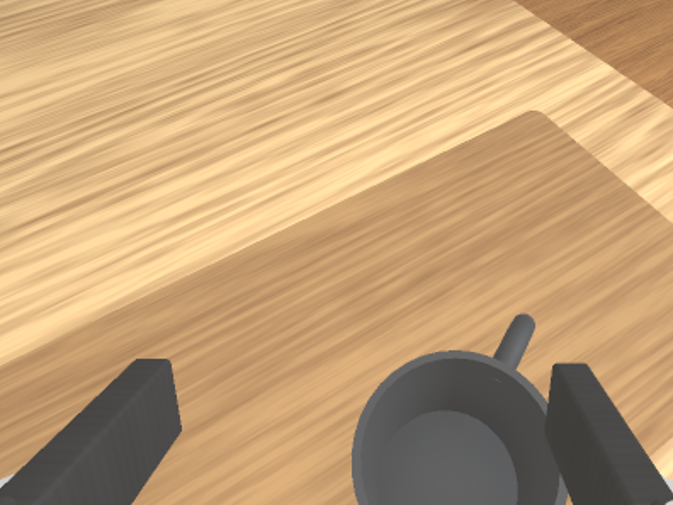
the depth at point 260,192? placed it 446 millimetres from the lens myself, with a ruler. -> 446 millimetres
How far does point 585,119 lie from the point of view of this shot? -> 443 millimetres
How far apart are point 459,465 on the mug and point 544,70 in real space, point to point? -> 424 millimetres
